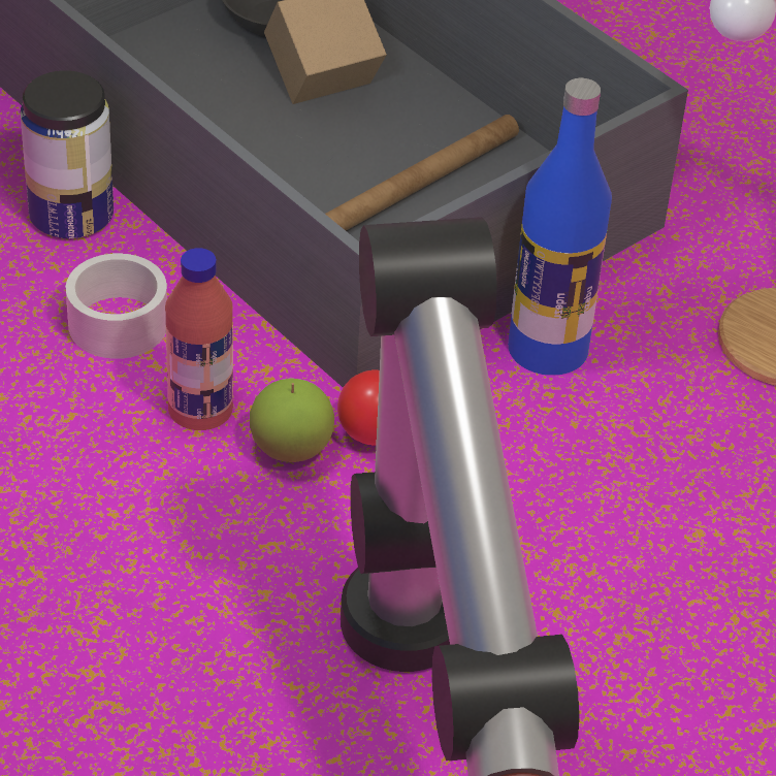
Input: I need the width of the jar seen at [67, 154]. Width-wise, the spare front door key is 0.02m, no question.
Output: 0.08m
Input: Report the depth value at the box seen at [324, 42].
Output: 2.31m
